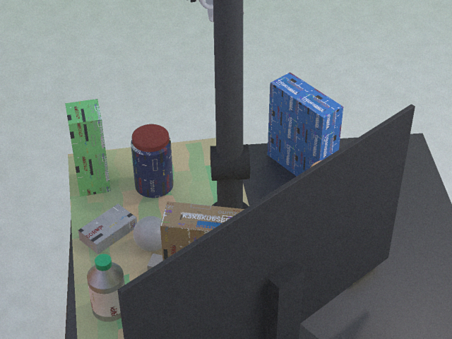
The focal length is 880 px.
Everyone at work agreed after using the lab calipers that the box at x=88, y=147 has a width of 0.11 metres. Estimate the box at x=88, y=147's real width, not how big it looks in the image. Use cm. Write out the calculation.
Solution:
Physical size ≈ 11.0 cm, as given
No estimate is needed, so the answer is 11.0 cm.
